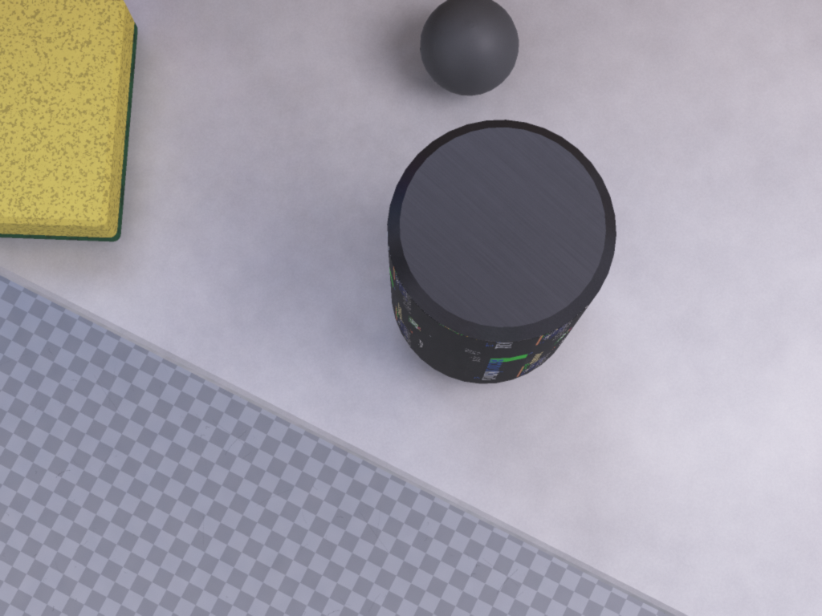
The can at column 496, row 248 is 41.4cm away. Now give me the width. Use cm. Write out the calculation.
Distance ~ 41.4 cm (from the question)
Opposite edges: (388, 257), (615, 244)
Span in pixels = sqrt((615 - 388)**2 + (257 - 244)**2) = 227 px
Focal length ~ 1290 px
True span = distance * span in pixels / focal length = 41.4 * 227 / 1290 = 7.3 cm
